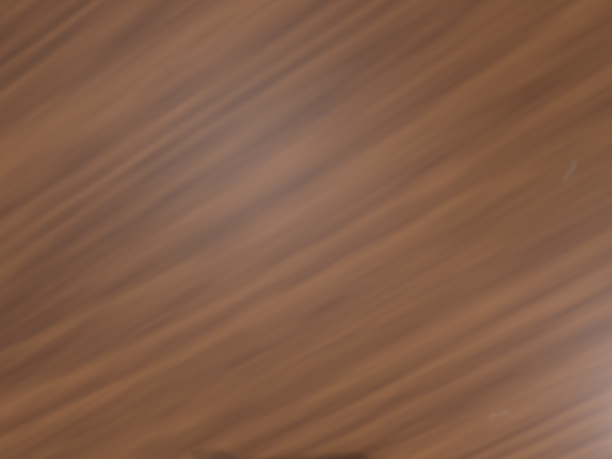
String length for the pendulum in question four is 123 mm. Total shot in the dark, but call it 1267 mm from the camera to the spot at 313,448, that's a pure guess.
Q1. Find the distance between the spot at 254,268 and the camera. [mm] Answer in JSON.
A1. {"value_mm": 223}

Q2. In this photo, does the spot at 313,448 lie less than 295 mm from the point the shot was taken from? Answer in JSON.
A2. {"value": true}

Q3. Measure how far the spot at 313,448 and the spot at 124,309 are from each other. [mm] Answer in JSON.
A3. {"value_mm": 83}

